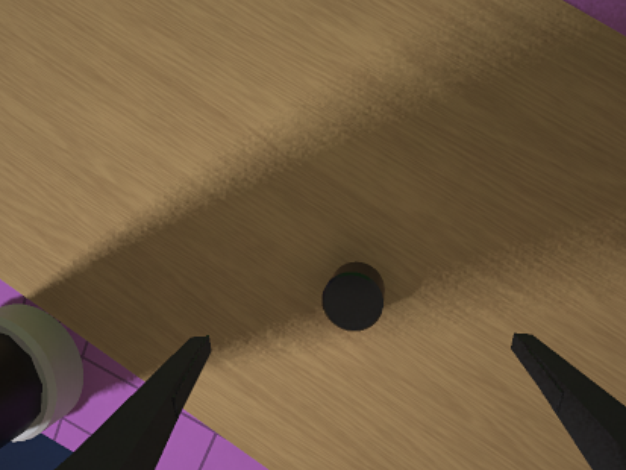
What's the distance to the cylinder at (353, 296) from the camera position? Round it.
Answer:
7 inches.
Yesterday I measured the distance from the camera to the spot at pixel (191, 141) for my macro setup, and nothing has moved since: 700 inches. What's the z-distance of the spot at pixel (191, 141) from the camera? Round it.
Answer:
That 700 inches doesn't fit this picture. I'd estimate 8 inches.
